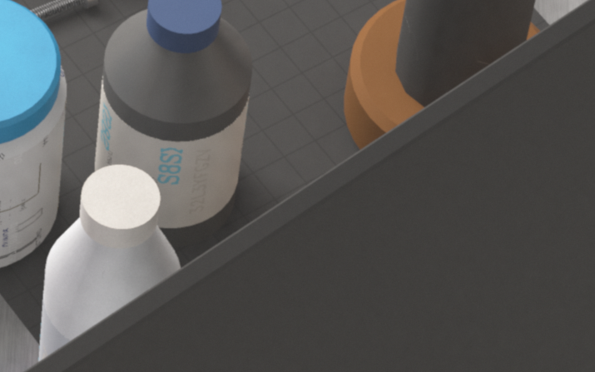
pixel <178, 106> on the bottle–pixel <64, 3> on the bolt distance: 0.16 m
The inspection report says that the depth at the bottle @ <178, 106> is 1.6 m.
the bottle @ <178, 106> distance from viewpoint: 1.6 m
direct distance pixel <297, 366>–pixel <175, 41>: 0.4 m
